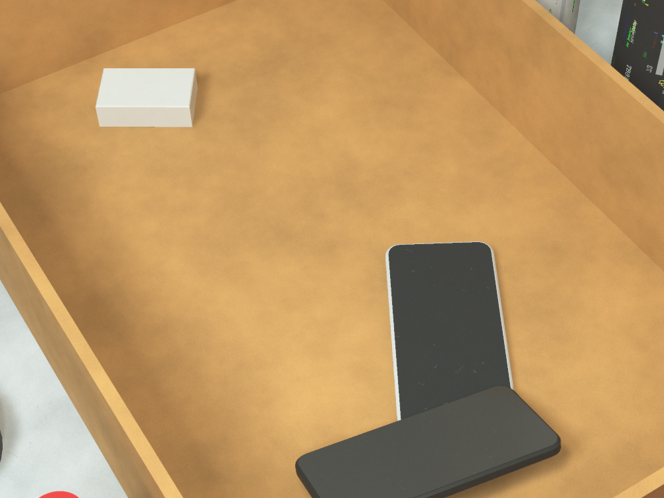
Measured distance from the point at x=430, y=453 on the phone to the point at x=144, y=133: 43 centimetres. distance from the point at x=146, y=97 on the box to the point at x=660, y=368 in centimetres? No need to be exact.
Straight line: 50 centimetres.

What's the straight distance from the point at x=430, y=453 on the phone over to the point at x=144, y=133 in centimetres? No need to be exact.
It's 43 centimetres.

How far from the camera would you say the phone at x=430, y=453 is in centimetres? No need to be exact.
It's 89 centimetres away.

